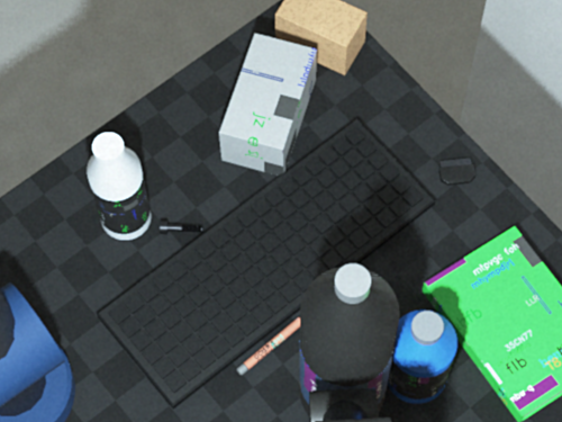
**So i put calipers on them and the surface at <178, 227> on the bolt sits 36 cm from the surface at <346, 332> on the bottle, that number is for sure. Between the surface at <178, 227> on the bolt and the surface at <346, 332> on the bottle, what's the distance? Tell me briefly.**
Based on your figure, 36 cm.

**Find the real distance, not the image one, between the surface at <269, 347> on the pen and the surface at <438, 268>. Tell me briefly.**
It comes to 20 cm.

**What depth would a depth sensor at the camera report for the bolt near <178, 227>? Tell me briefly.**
Depth: 158 cm.

